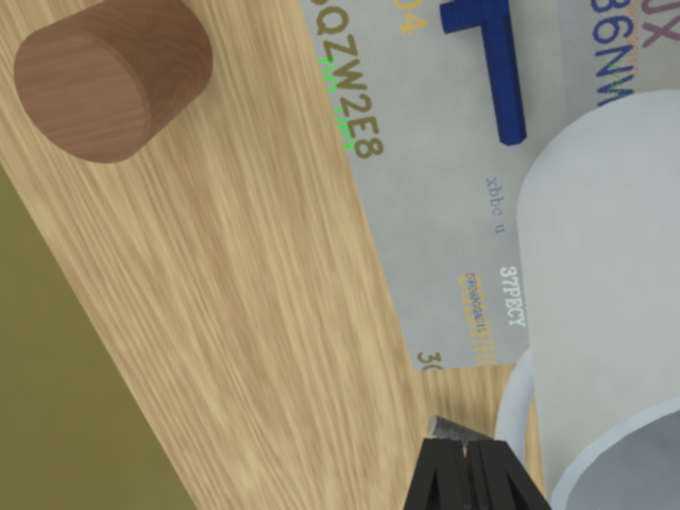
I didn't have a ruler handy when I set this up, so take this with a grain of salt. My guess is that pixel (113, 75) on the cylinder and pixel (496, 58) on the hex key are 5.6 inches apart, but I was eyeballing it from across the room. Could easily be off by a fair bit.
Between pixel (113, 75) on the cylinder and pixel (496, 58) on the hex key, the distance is 4.2 inches.
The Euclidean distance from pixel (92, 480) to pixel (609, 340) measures 97.8 inches.
